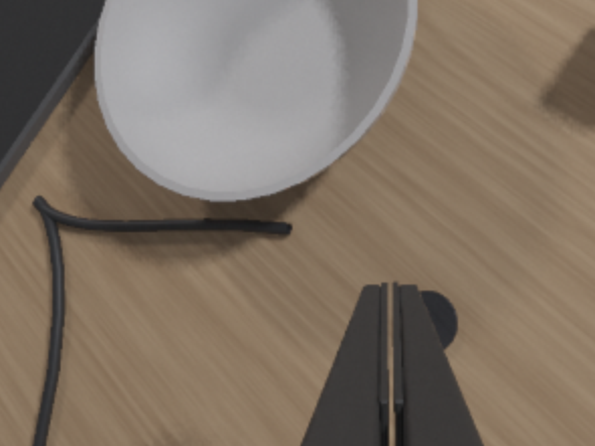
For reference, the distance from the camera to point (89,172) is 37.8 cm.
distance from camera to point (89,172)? 37.8 cm from the camera.
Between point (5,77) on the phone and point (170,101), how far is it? It comes to 12.6 cm.
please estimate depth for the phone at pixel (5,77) The camera is 40.1 cm from the phone at pixel (5,77).
